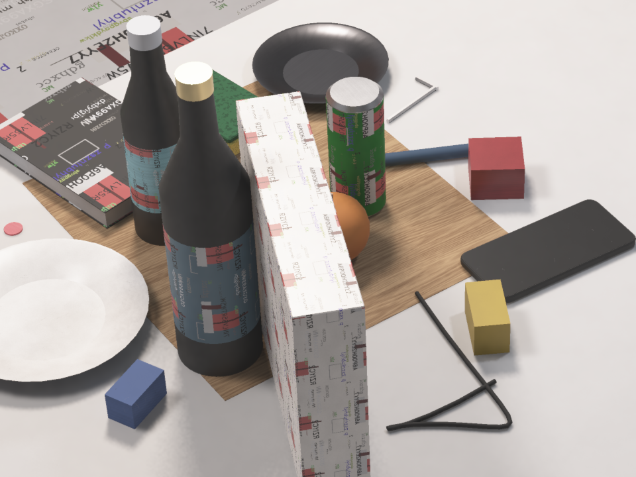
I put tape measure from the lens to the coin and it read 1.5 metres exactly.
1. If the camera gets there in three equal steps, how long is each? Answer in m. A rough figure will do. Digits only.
0.5
